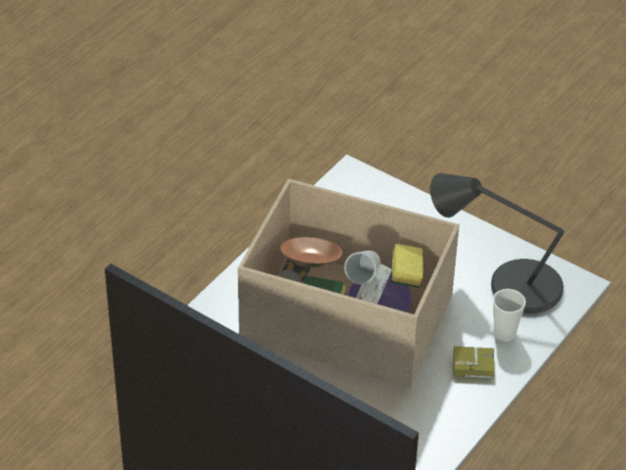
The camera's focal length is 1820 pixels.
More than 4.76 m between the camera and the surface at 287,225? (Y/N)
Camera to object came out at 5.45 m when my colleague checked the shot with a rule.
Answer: Y
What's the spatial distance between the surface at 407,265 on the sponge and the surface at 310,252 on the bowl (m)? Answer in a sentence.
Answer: It comes to 0.31 m.
